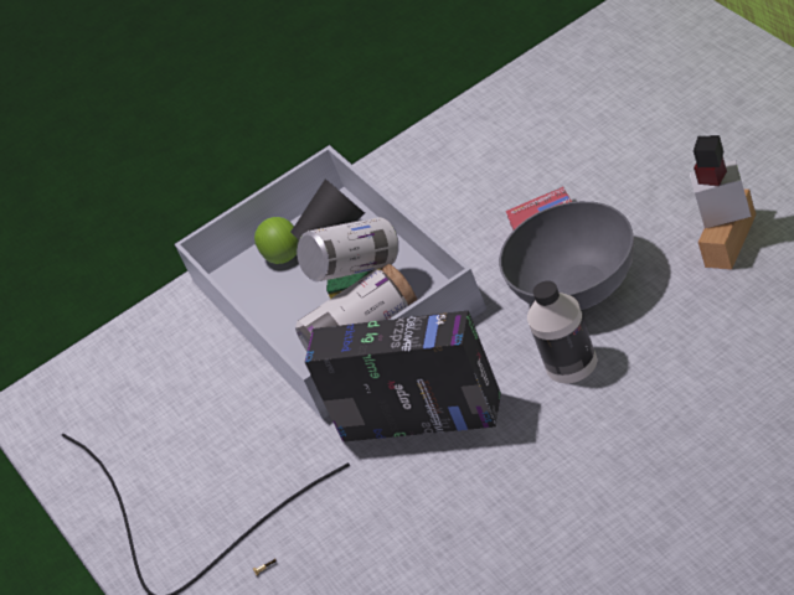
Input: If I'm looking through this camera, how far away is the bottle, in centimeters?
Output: 260 centimetres.
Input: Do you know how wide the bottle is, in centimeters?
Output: 6 centimetres.
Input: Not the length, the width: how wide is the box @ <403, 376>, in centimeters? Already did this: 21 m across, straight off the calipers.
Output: It looks closer to 21 centimetres, so I'd double-check that 21 m.
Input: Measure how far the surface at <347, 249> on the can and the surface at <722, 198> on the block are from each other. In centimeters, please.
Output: 48 centimetres.
